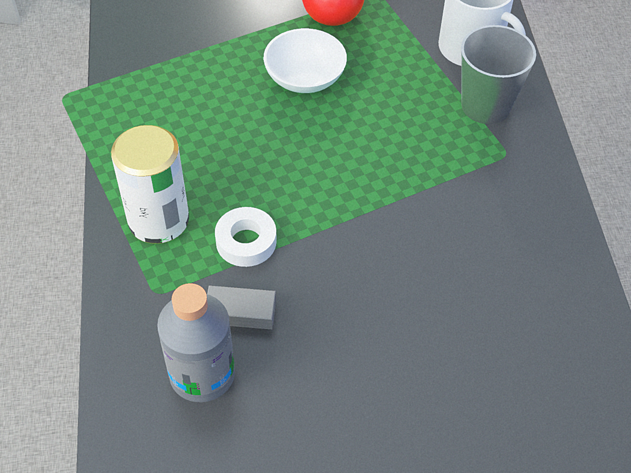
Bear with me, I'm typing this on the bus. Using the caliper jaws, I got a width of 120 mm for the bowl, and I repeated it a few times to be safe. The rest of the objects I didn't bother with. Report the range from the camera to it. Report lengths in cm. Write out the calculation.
Real size ≈ 12.0 cm (given)
Edge pixels: (264, 60), (346, 60)
Size in pixels = 346 - 264 = 82 px
Focal length ≈ 970 px
Depth = focal length * real size / size in pixels = 970 * 12.0 / 82 = 142.0 cm
